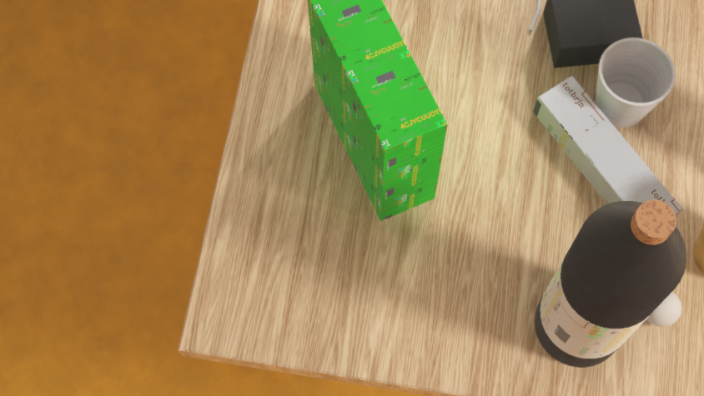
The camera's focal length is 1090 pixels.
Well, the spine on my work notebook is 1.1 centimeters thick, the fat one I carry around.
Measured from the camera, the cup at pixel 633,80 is 117.5 centimeters away.
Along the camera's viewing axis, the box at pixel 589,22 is 116.5 centimeters out.
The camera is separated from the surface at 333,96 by 110.4 centimeters.
